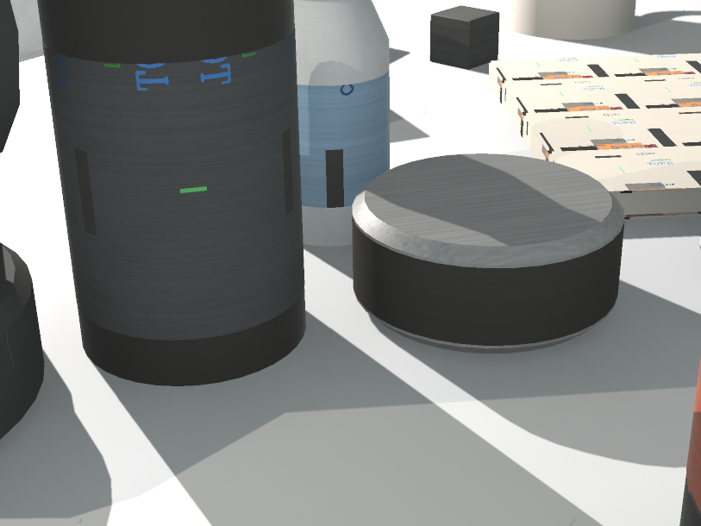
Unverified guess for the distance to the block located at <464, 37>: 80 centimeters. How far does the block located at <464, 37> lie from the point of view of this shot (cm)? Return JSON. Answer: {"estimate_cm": 61}
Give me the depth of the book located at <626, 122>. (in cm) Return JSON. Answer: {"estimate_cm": 49.7}
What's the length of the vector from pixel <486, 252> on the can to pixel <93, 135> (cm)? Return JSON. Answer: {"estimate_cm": 11.3}
